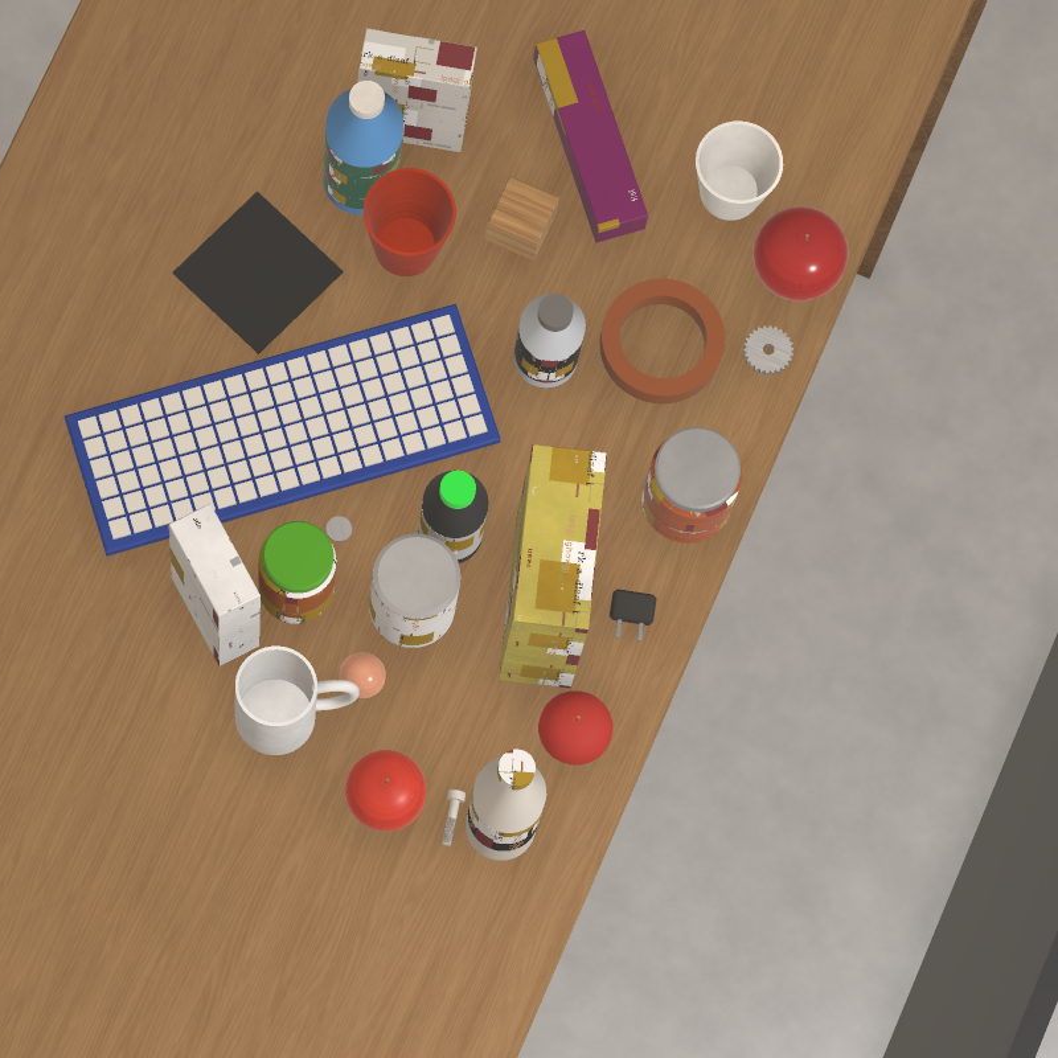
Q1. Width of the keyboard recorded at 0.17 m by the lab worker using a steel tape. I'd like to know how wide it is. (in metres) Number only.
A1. 0.17

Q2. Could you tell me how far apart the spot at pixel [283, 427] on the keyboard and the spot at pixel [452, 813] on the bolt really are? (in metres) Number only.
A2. 0.48

